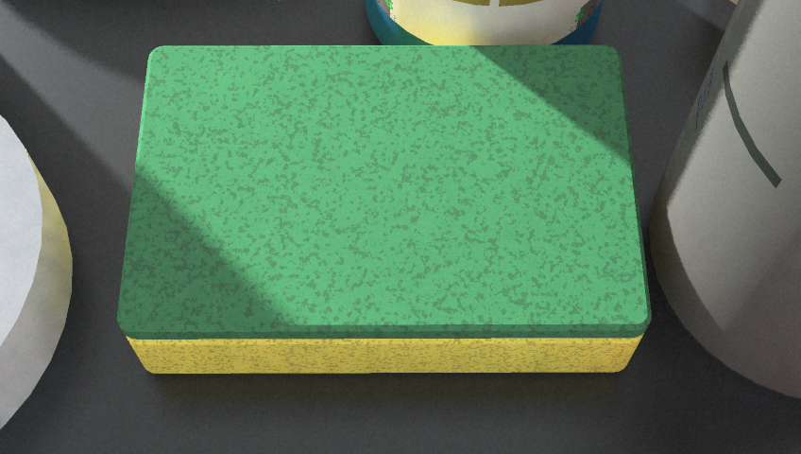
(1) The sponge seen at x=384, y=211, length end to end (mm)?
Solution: That's around 106 mm.
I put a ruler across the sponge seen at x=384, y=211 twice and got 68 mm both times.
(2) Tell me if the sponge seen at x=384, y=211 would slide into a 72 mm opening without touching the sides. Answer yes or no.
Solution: yes
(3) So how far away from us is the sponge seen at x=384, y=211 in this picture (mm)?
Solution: 213 mm.
